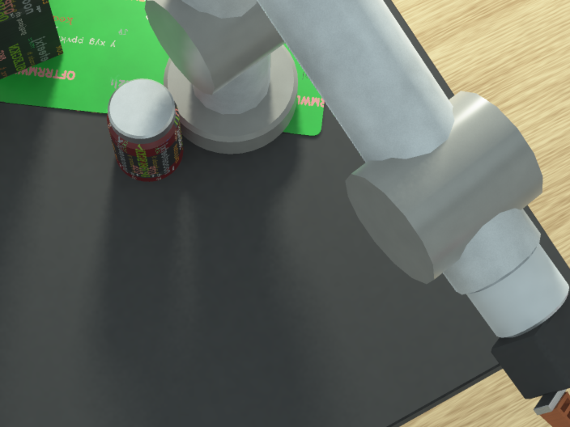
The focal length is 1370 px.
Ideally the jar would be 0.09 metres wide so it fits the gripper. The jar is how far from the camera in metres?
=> around 1.21 metres
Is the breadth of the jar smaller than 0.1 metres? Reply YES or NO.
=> YES
